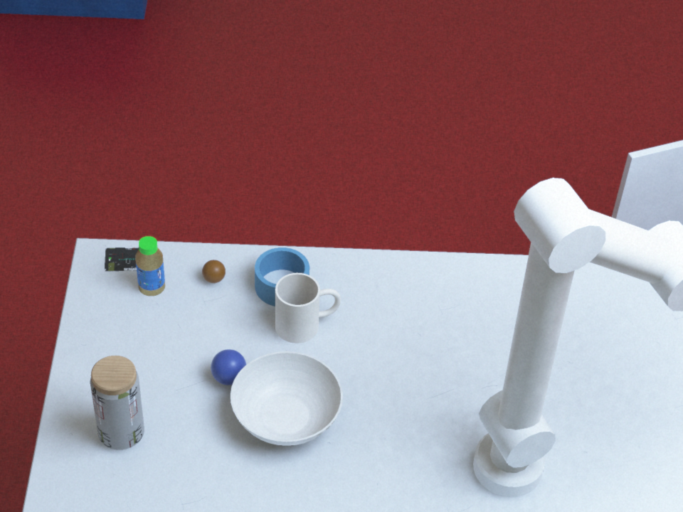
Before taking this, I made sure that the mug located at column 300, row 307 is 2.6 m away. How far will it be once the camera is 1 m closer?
That comes to 1.6 m.
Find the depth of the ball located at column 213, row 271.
The camera is 2.74 m from the ball located at column 213, row 271.
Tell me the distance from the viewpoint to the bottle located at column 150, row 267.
The camera is 2.68 m from the bottle located at column 150, row 267.
